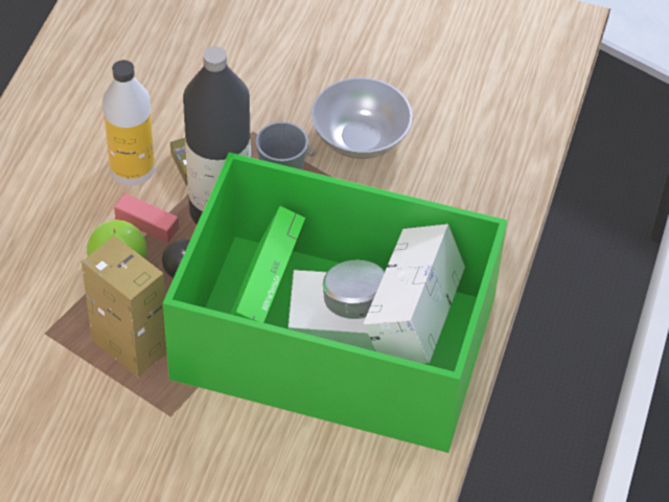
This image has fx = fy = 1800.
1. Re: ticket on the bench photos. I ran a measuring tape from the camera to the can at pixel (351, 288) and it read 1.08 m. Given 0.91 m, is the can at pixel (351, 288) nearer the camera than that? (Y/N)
N
